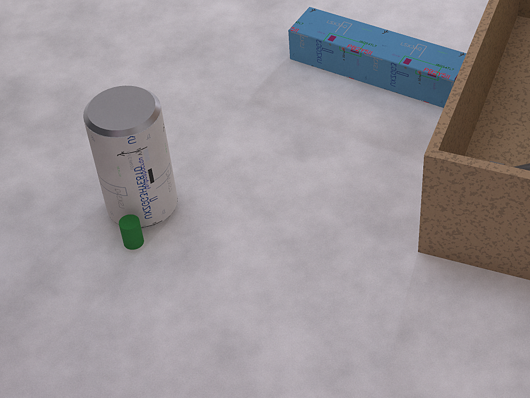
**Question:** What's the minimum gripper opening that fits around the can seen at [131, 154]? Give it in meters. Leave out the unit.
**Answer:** 0.064

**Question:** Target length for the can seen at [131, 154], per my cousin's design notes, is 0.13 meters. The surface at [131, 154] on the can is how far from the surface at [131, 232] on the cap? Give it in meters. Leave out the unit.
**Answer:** 0.077

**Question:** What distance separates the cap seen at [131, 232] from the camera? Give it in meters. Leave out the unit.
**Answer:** 0.904

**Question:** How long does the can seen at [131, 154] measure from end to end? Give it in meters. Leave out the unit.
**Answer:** 0.132

